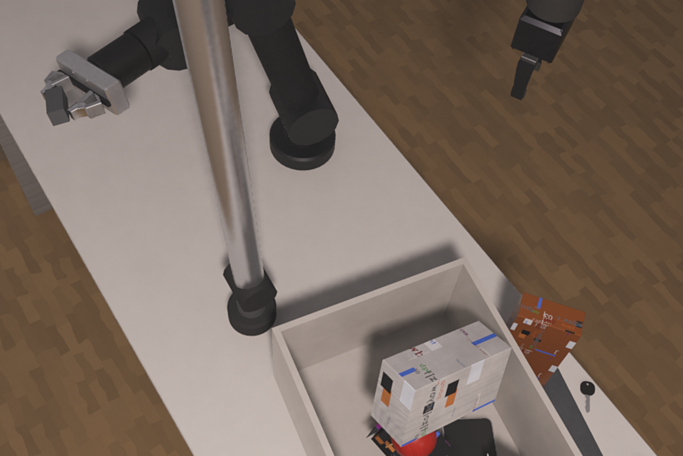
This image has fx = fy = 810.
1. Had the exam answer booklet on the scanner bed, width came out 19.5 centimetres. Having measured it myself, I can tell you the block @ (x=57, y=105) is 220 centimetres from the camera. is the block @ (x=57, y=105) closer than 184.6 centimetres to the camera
no
